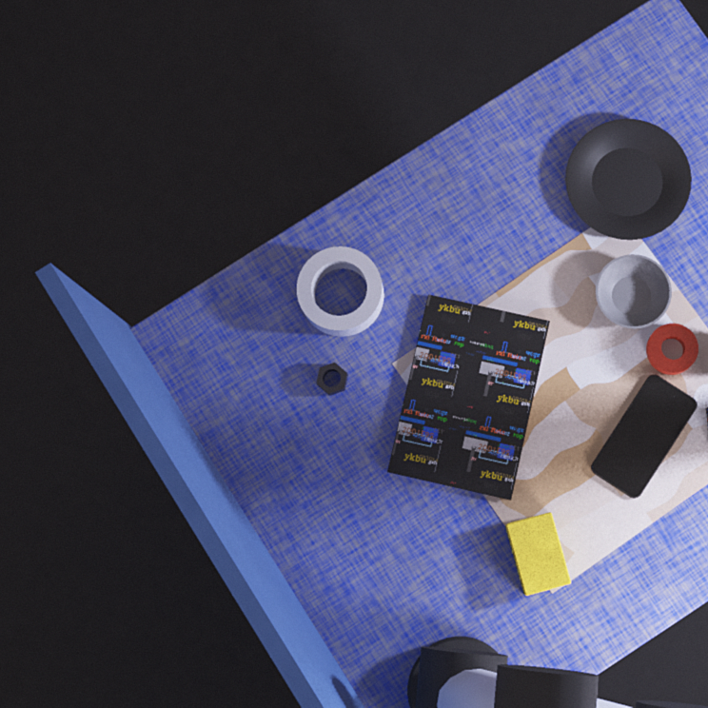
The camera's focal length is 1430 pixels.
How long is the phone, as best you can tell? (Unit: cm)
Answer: 16 centimetres
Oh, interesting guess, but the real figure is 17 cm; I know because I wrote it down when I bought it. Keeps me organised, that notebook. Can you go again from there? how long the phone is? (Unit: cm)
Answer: 17 centimetres
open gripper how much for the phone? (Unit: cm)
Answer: 8 centimetres
